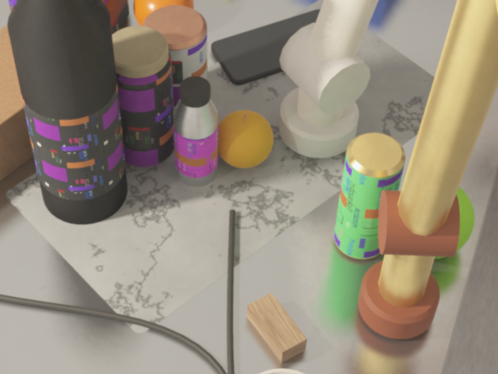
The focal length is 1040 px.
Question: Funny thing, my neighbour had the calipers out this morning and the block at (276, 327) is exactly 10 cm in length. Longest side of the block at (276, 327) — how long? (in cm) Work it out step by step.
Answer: Physical span = 10.0 cm, as given
So the length is 10.0 cm.
